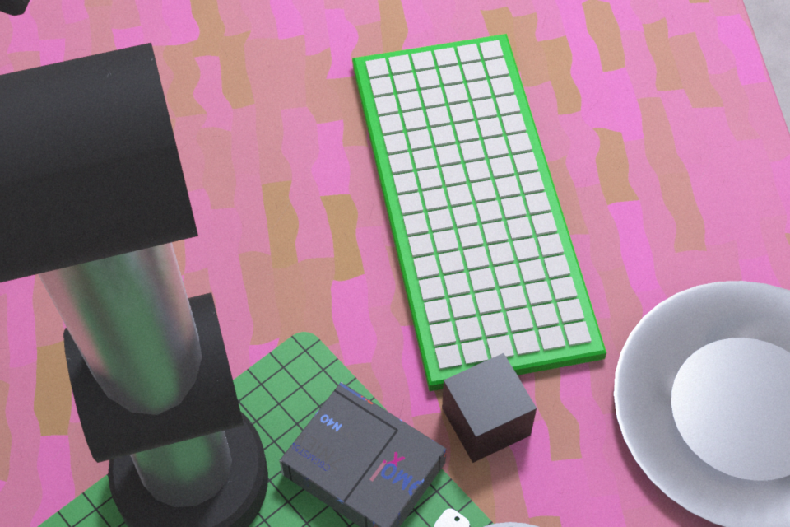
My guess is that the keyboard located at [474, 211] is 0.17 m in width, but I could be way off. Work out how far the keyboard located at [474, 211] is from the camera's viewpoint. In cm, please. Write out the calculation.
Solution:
Physical size ≈ 13.1 cm
Opposite edges: (391, 229), (556, 190)
Size in the image = sqrt((556 - 391)^2 + (229 - 190)^2) = 170 px
Focal length ≈ 1350 px
Distance from the camera = focal length * physical size / size in the image = 1350 * 13.1 / 170 = 104.0 cm
